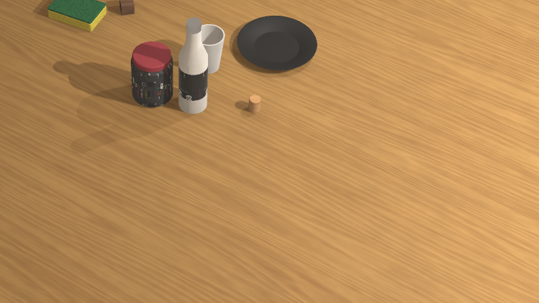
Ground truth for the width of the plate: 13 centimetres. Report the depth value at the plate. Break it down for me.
True size ≈ 13.0 cm (your figure)
Edges: (237, 43), (316, 43)
Size in pixels = 316 - 237 = 79 px
Focal length ≈ 1110 px
Distance = focal length · true size / size in pixels = 1110 · 13.0 / 79 = 182.7 cm
